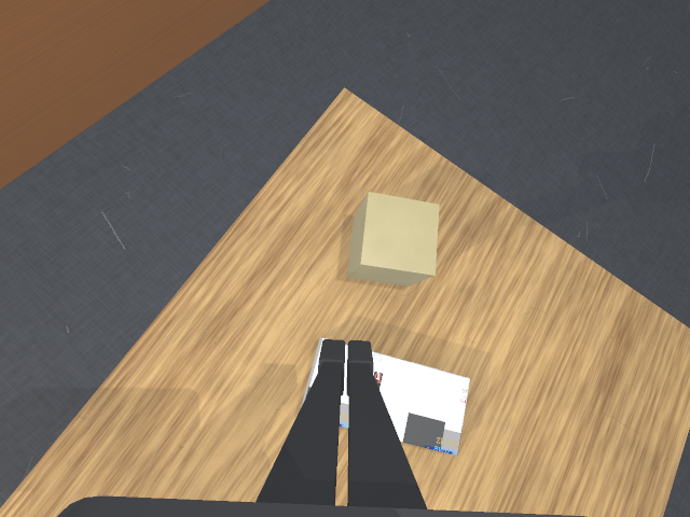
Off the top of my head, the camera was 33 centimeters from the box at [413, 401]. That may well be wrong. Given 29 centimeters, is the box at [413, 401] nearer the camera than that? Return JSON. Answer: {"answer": true}
